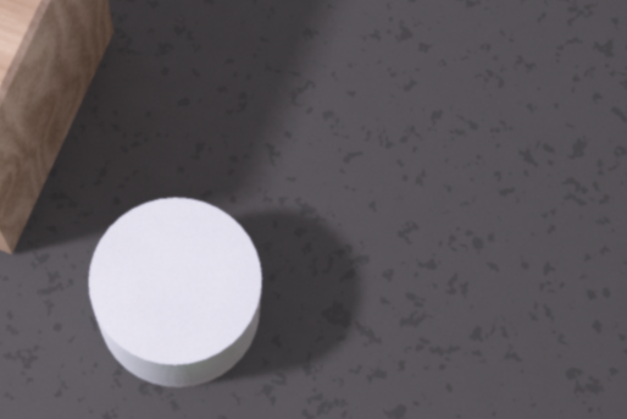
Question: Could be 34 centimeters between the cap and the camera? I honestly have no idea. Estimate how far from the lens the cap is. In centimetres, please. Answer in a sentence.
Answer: I'd estimate 32.1 centimetres.

